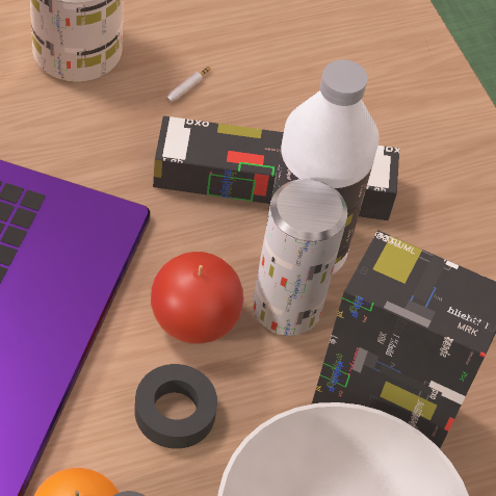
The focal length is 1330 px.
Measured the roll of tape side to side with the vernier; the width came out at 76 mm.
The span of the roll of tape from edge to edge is 76 mm.
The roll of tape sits 1237 mm from the camera.
